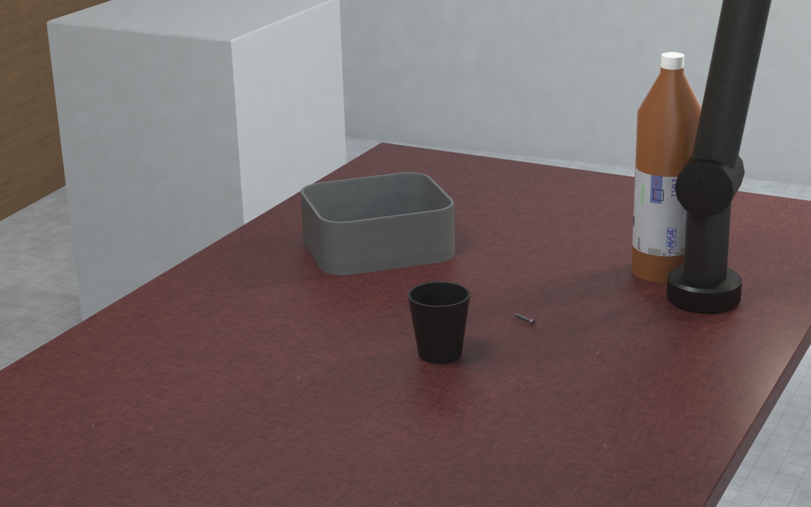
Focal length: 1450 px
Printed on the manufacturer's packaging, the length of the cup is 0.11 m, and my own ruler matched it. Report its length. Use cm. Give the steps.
True size ≈ 11.0 cm (your figure)
So the length is 11.0 cm.
